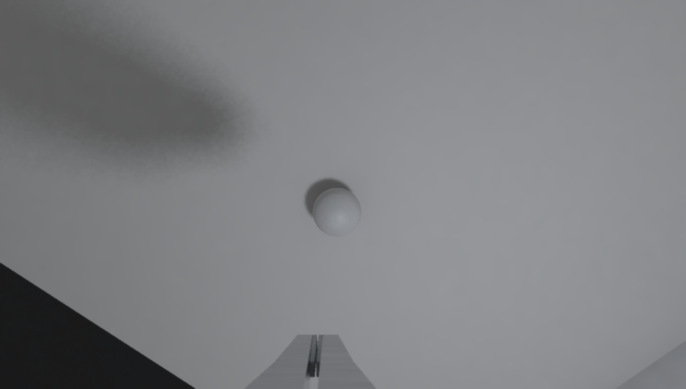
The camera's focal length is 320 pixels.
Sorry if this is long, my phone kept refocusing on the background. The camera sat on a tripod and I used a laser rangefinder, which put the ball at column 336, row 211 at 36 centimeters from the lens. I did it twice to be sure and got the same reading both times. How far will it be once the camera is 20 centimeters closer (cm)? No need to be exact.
16
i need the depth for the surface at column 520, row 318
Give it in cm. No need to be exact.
47
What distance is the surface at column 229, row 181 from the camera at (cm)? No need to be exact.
41
